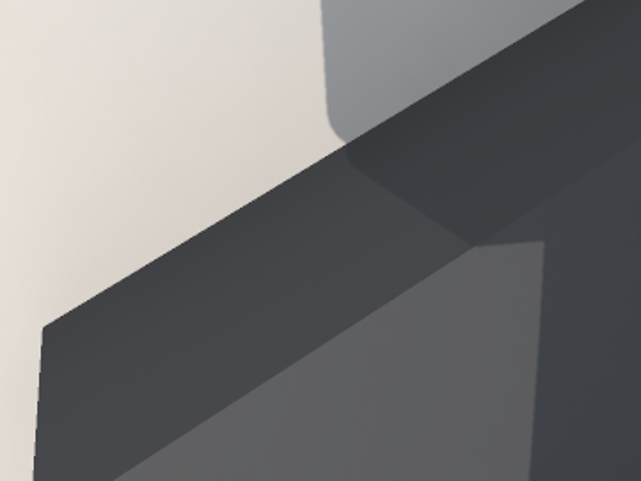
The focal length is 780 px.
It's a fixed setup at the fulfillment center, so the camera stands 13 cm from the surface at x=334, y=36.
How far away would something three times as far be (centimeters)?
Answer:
39
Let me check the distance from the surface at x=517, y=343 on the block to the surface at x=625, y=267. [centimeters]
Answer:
1.3
